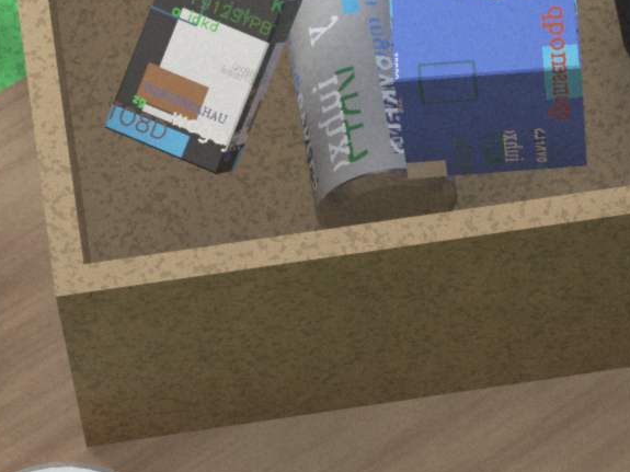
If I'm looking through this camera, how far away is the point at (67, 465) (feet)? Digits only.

4.7

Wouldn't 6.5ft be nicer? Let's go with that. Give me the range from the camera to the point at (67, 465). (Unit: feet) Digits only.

4.7

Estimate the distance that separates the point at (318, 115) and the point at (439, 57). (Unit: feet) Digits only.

0.3

